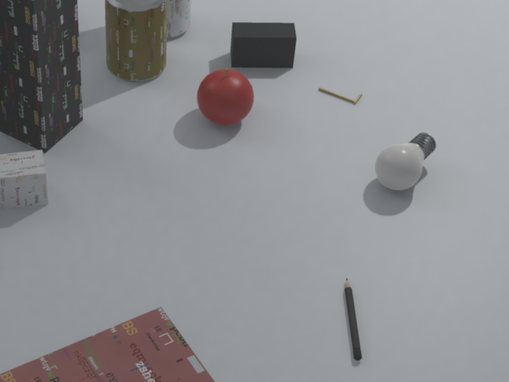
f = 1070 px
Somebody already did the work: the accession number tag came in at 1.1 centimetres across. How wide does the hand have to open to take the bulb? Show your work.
Depth: about 114.1 cm
Endpoints: (400, 144), (415, 182)
Span in pixels = sqrt((415 - 400)^2 + (182 - 144)^2) = 41 px
True span = depth * span in pixels / focal length = 114.1 * 41 / 1070 = 4.4 cm
